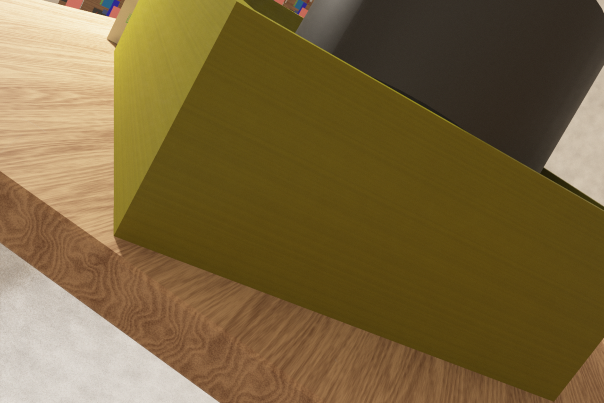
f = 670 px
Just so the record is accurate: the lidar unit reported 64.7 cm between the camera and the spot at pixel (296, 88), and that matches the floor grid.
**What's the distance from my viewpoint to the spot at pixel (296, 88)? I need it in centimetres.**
64.7 cm.

